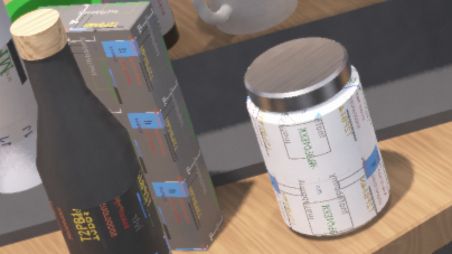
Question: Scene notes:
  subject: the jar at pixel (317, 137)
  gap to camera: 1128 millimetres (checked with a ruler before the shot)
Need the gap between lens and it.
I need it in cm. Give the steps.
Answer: Distance from the camera ≈ 112.8 cm (given)
So the depth is 112.8 cm.
